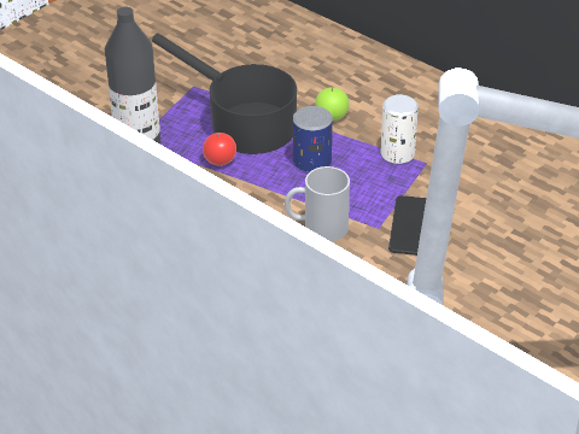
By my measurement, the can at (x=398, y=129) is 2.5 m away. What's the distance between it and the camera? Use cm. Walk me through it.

Depth ≈ 250.0 cm (given)
There's nothing to calculate: the depth is 250.0 cm.
